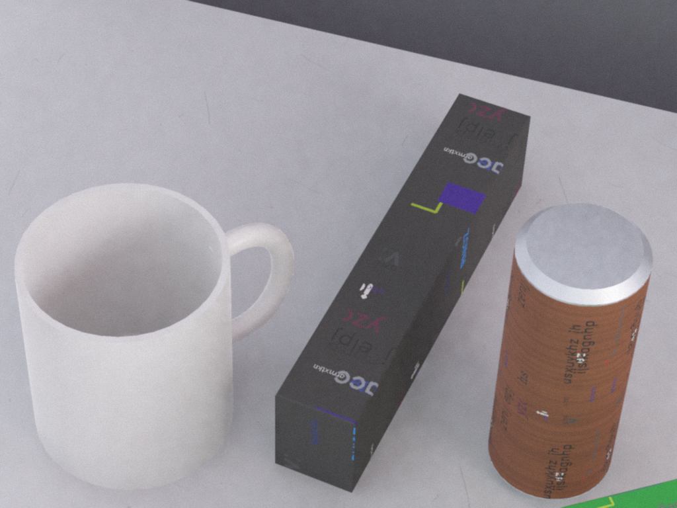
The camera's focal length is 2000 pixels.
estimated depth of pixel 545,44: 106.3 centimeters
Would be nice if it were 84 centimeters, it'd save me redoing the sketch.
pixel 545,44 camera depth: 106.3 centimeters
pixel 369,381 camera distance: 82.8 centimeters
